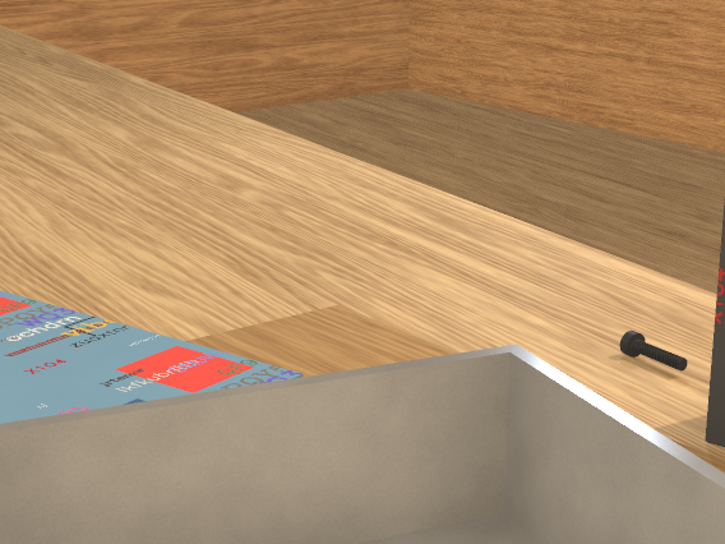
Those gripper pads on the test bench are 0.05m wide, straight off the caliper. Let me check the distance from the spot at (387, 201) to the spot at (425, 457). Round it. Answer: around 0.47m
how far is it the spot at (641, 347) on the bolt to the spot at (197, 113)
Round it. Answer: around 0.67m
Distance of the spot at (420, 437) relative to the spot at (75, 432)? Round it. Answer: around 0.11m
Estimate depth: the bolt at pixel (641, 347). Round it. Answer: around 0.64m
